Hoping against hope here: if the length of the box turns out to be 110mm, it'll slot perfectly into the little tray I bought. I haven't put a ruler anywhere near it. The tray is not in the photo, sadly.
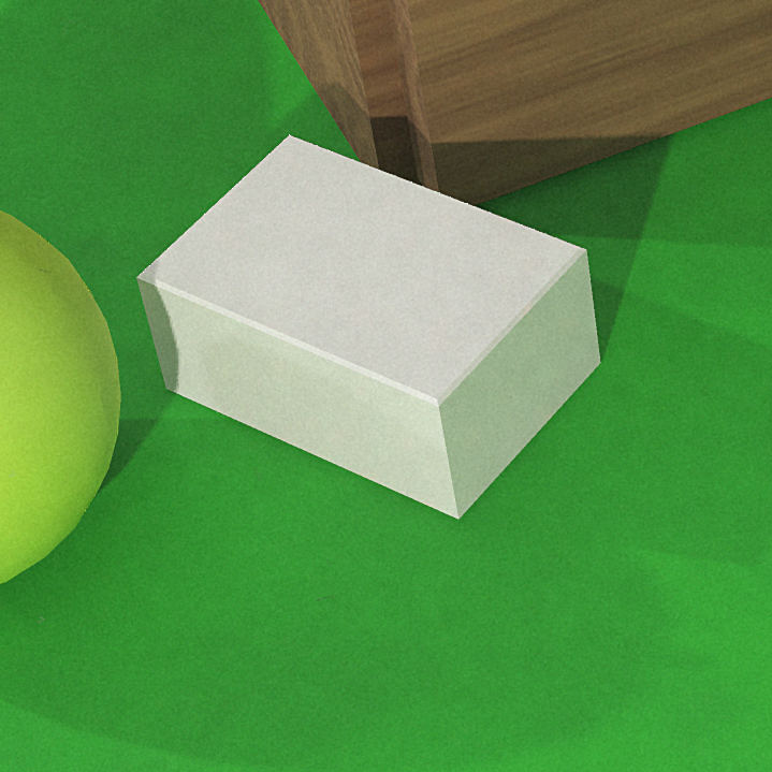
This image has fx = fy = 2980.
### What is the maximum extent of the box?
79mm

